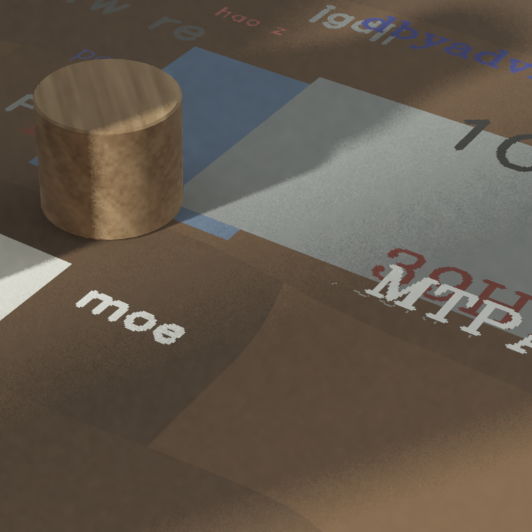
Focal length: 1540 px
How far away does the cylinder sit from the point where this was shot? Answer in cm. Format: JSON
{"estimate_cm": 30.6}

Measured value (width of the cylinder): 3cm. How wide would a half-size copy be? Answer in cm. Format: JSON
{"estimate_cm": 1.5}

